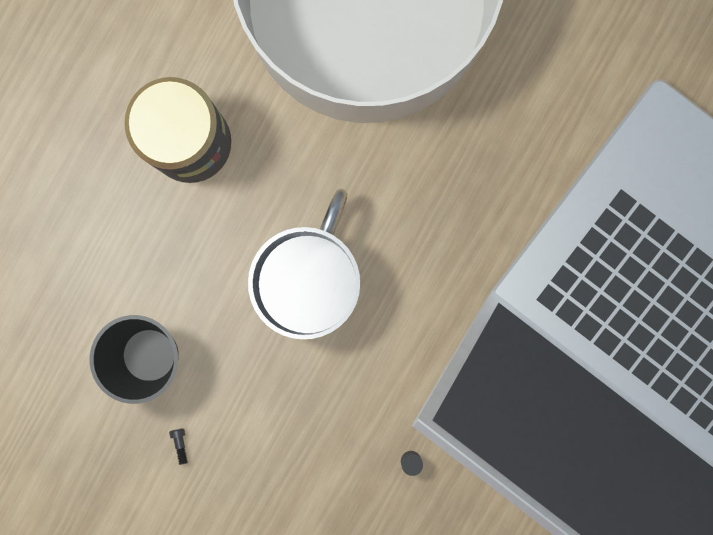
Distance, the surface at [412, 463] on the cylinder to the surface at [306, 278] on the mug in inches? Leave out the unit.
6.6
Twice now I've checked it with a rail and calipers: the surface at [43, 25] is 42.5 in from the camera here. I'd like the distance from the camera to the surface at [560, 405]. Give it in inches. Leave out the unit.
39.2
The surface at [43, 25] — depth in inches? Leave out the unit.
42.5
